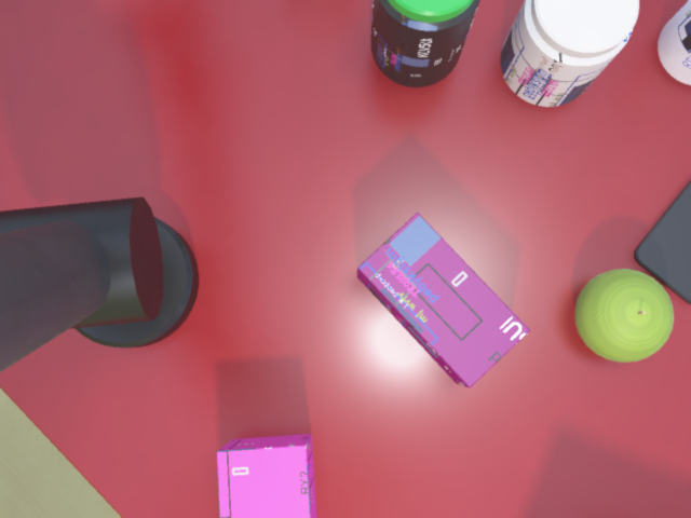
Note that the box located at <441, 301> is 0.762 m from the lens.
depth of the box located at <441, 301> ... 0.762 m
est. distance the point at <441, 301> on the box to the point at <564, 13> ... 0.302 m
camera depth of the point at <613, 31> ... 0.733 m
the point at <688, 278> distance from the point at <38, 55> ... 0.791 m
